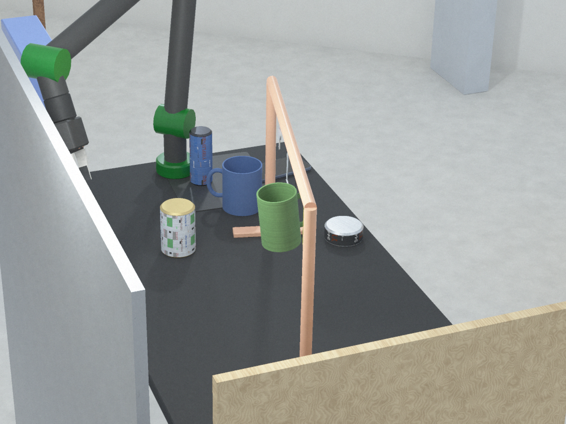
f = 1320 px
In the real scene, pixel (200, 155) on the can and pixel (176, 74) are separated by 19 cm, point to point.
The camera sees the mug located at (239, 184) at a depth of 293 cm.
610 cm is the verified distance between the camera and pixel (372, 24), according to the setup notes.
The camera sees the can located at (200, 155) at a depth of 307 cm.
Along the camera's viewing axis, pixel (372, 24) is 610 cm out.
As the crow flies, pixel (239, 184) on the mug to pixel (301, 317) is 64 cm.
